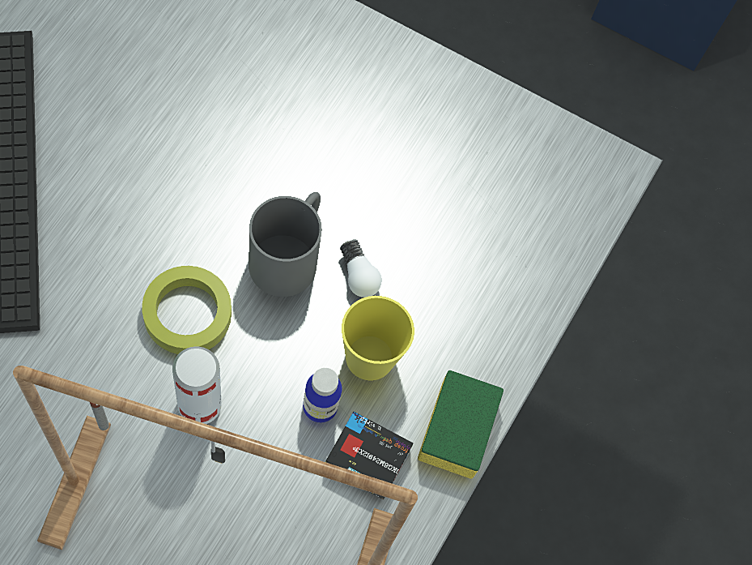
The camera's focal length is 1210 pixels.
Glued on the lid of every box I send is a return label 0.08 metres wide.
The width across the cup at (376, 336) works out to 0.09 metres.
